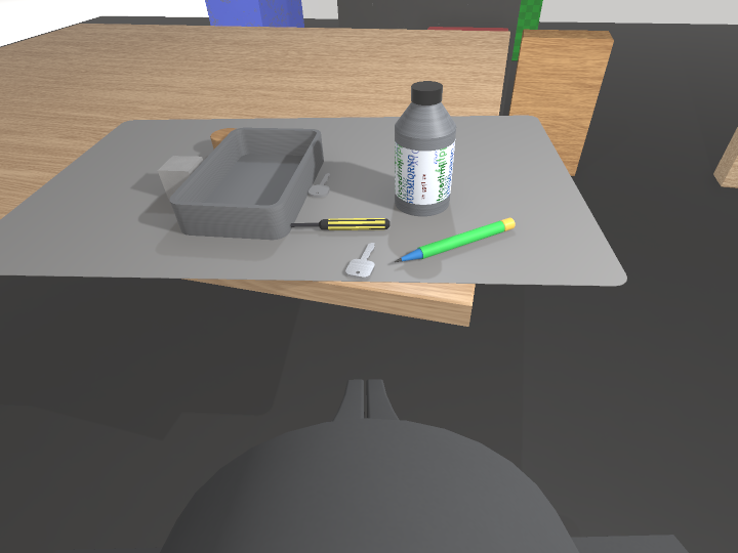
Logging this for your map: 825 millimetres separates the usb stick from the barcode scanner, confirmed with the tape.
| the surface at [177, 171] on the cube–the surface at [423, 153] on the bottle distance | 280 millimetres |
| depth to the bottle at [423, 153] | 432 millimetres |
